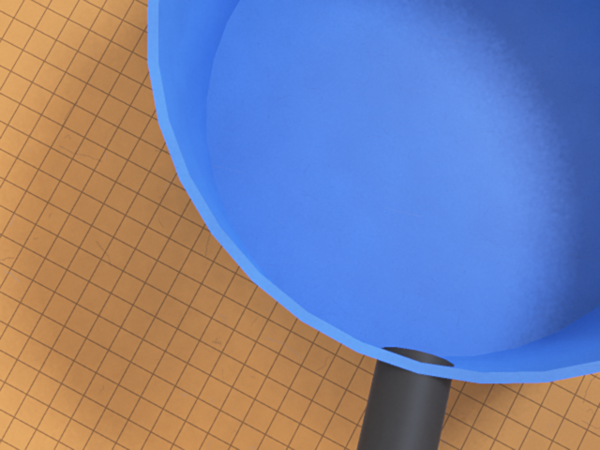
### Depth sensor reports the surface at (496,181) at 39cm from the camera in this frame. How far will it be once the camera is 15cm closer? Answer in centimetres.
That comes to 24cm.

